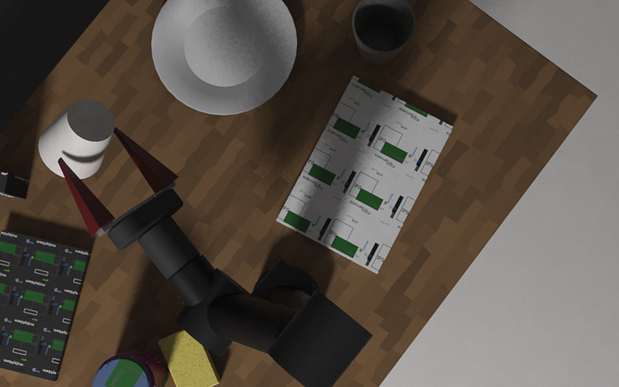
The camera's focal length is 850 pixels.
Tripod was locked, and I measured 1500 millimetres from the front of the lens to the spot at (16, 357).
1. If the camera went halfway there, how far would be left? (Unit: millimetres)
750 millimetres
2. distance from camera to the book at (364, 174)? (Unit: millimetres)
1537 millimetres
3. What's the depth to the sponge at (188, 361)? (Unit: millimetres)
1484 millimetres
